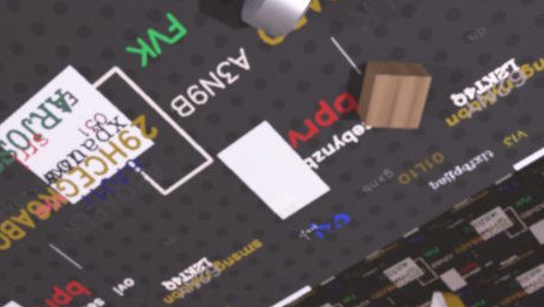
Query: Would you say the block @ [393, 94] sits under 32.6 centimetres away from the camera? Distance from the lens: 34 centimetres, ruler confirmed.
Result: No
